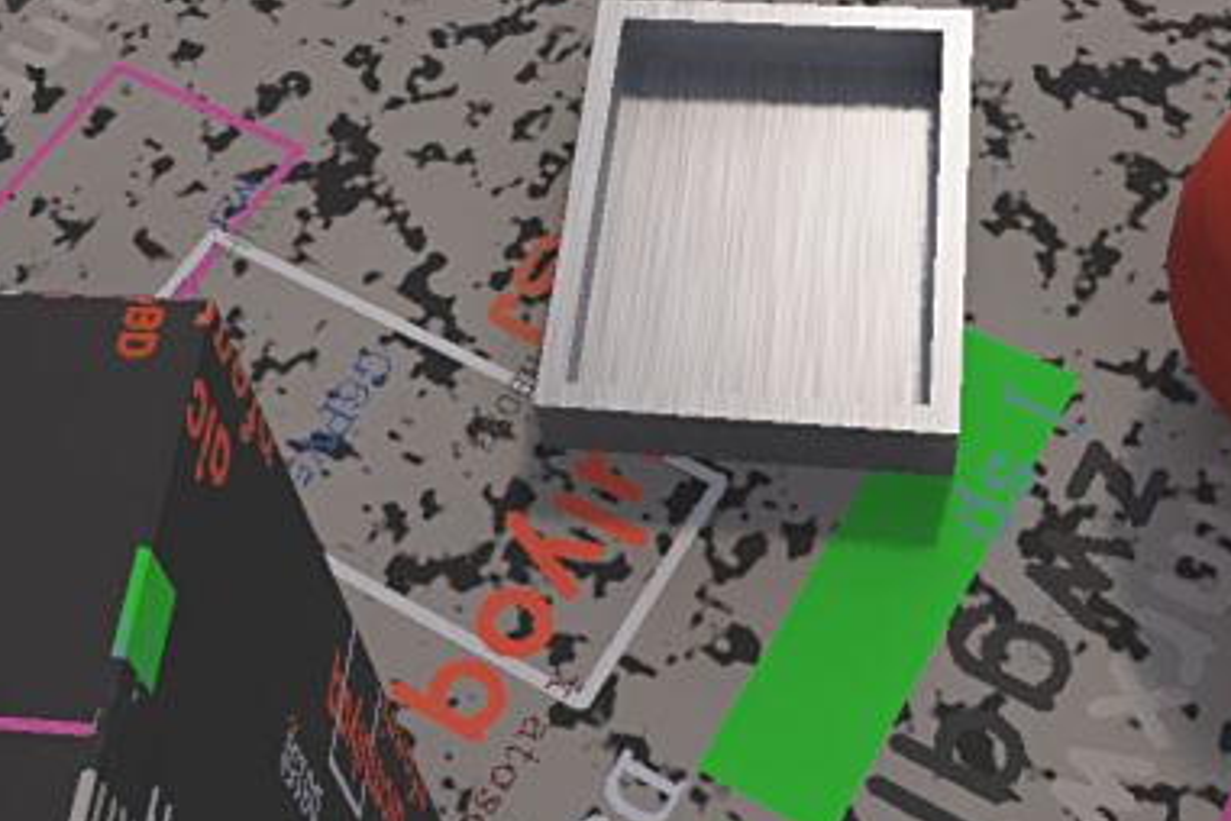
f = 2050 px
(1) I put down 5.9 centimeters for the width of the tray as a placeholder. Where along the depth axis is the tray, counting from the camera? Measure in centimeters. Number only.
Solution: 40.5
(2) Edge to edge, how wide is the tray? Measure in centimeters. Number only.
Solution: 7.6
